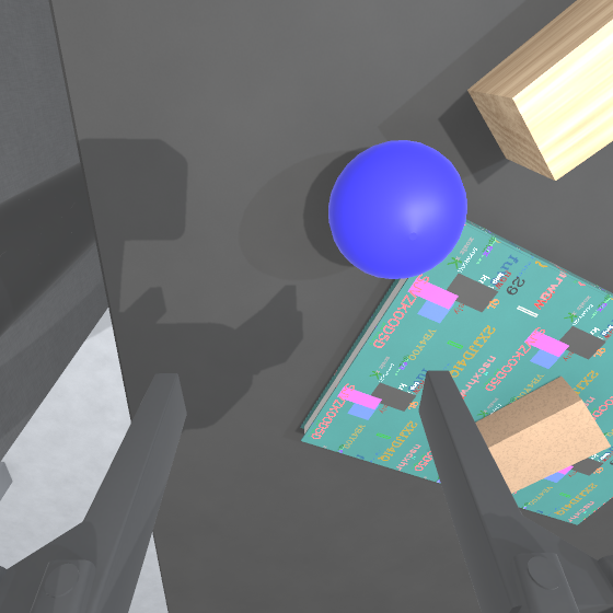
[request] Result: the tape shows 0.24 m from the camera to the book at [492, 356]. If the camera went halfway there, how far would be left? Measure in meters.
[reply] 0.12
